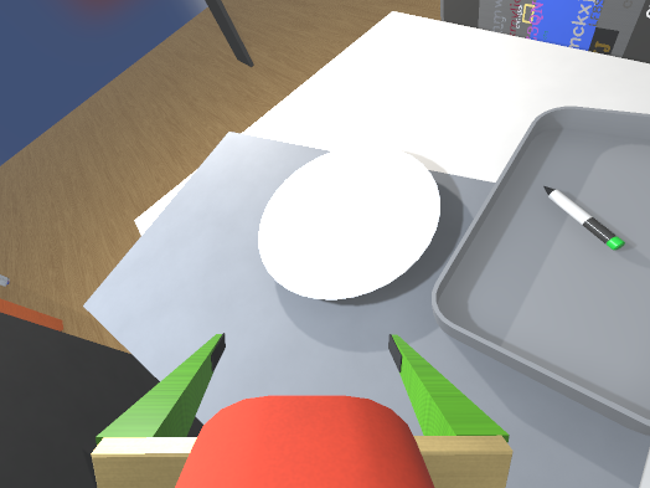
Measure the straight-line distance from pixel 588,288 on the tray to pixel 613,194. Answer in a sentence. I'd say 4.2 inches.
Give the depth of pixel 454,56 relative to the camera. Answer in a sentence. Its depth is about 20.6 inches.
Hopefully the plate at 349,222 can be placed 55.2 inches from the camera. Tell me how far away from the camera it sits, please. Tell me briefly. Depth: 16.3 inches.
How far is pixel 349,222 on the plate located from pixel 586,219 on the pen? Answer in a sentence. That's roughly 9.3 inches.
